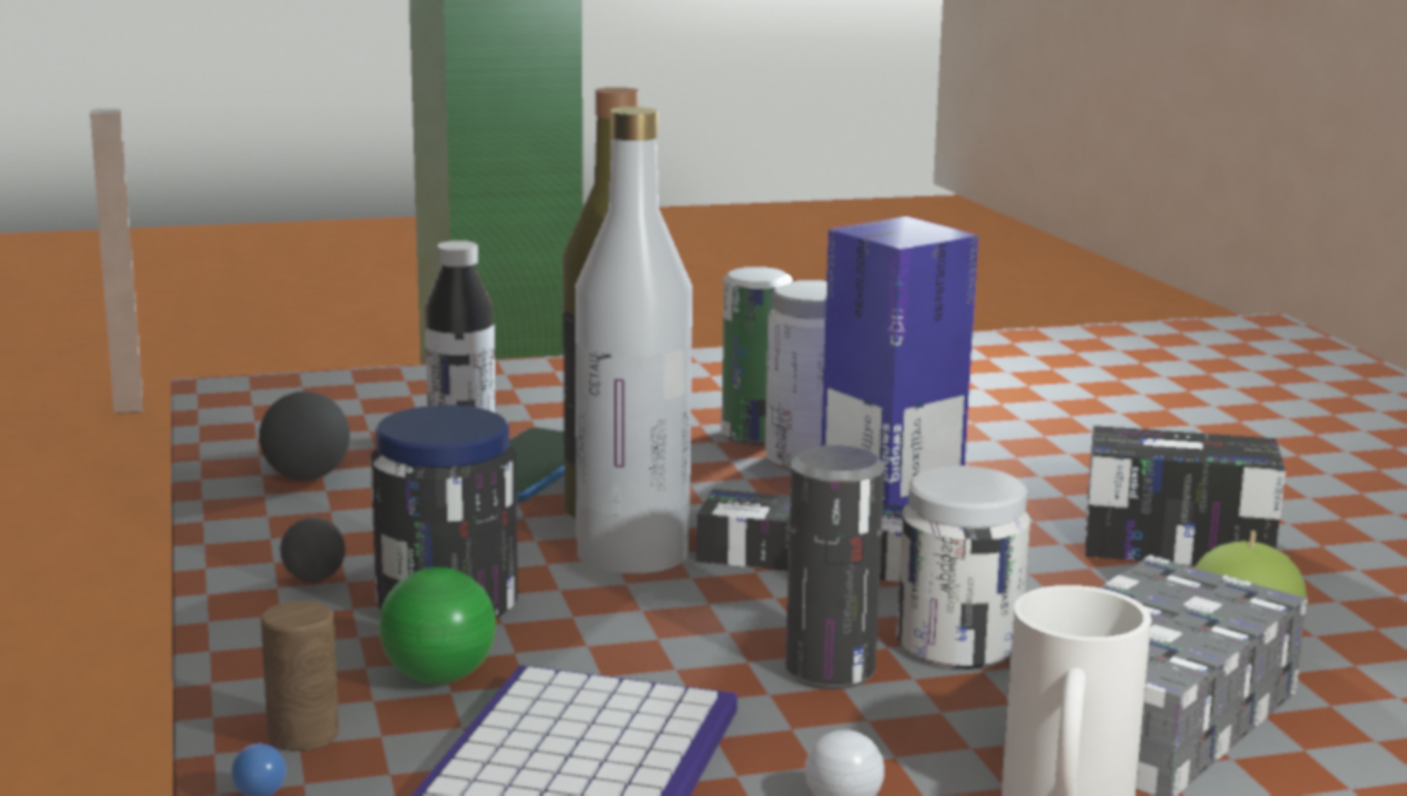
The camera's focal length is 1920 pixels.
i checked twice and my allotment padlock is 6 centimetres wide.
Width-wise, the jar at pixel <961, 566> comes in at 7 centimetres.
